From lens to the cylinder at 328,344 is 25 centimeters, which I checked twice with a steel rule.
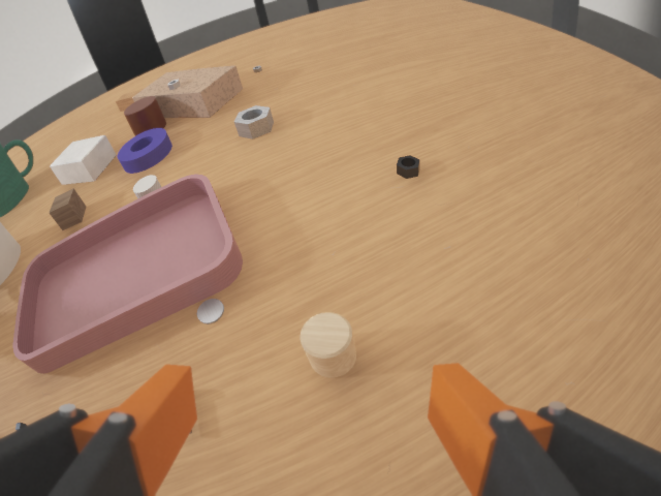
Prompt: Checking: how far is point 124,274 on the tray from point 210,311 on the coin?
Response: ~13.2 centimeters

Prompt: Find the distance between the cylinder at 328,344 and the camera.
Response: 25 centimeters

